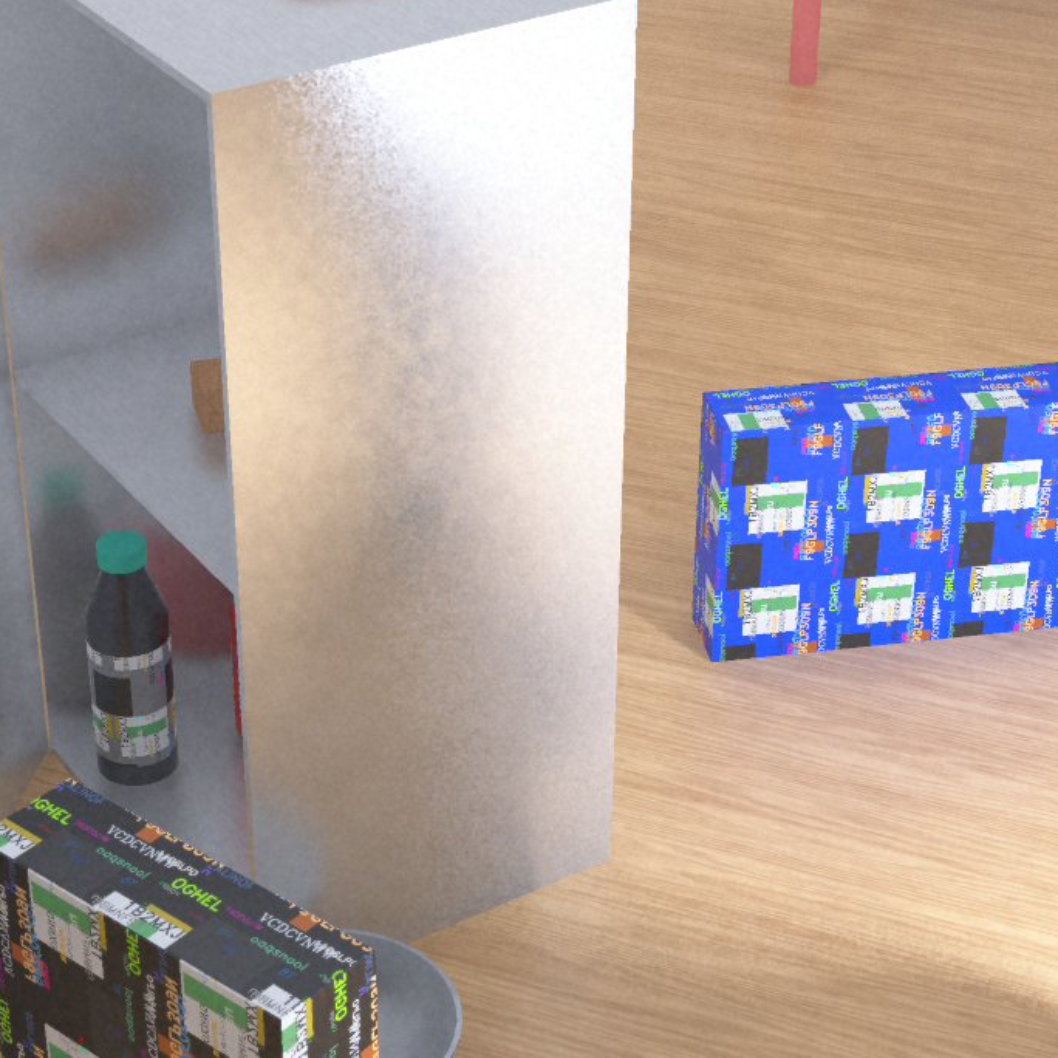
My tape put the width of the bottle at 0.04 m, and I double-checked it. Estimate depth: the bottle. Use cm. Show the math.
Physical span ≈ 4.0 cm (from the question)
Opposite edges: (89, 661), (171, 654)
Apparent span = √((171 − 89)² + (661 − 654)²) = 82 px
Focal length ≈ 2660 px
Distance from the camera = focal length × physical span / apparent span = 2660 × 4.0 / 82 = 129.8 cm
